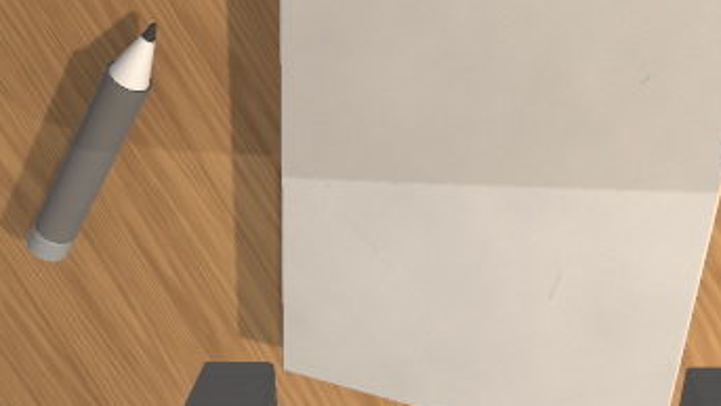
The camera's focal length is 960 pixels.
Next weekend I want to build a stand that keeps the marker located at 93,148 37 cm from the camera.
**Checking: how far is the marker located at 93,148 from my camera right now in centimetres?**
approximately 40.7 centimeters

